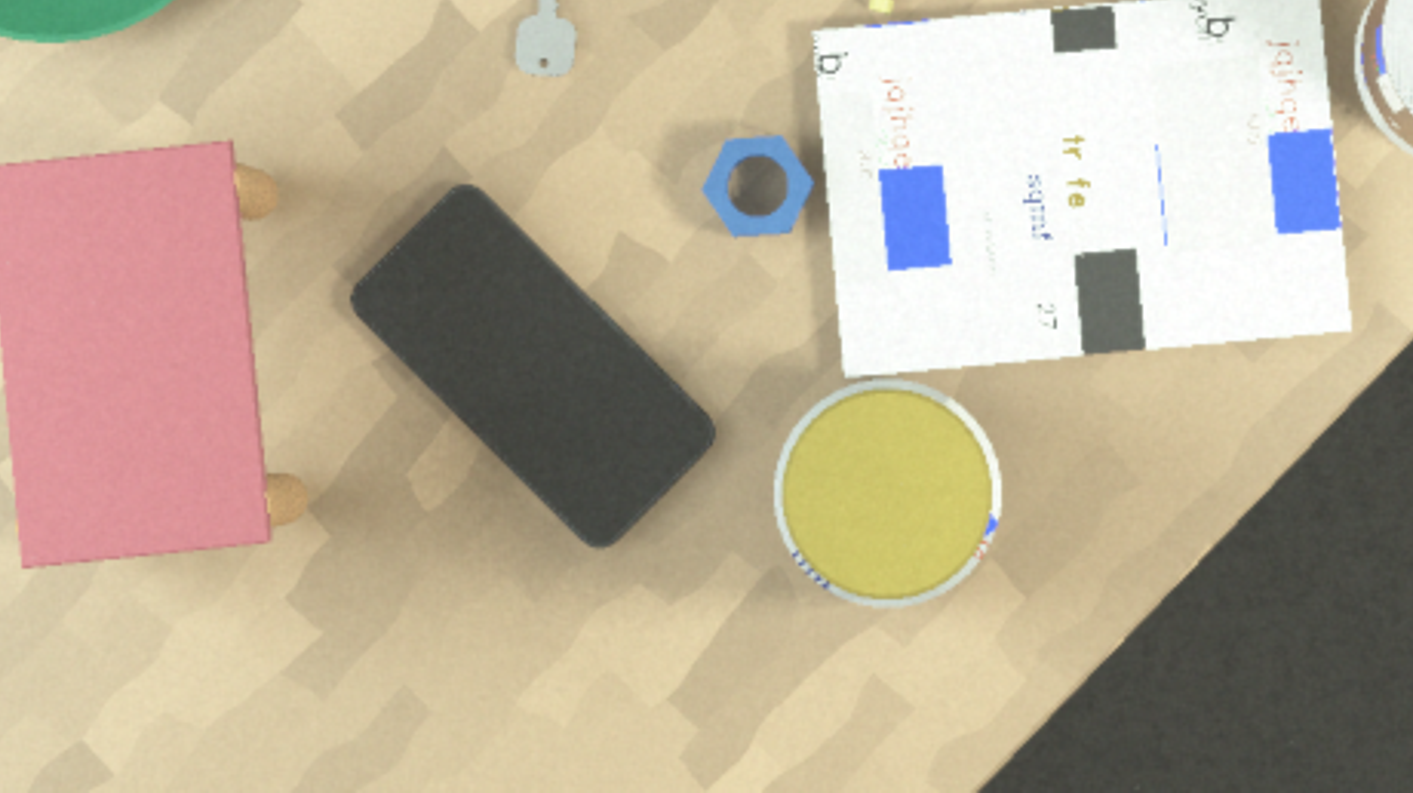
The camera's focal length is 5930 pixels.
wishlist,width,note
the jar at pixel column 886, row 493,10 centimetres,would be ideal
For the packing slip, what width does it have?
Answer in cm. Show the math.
Distance from the camera ~ 225.8 cm
Endpoints: (775, 493), (999, 493)
Size in pixels = 999 - 775 = 224 px
Actual size = distance from the camera * size in pixels / focal length = 225.8 * 224 / 5930 = 8.5 cm
